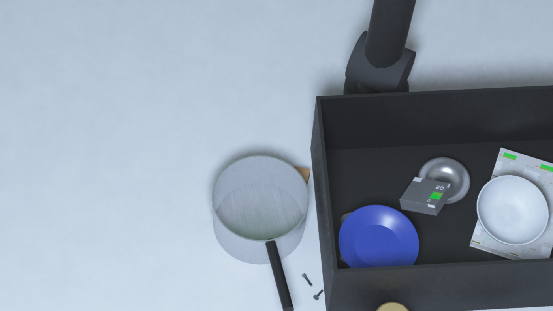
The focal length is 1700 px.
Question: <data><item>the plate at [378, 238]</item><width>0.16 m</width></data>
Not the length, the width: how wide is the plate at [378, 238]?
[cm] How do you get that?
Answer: True size ~ 16.0 cm, as given
So the width is 16.0 cm.
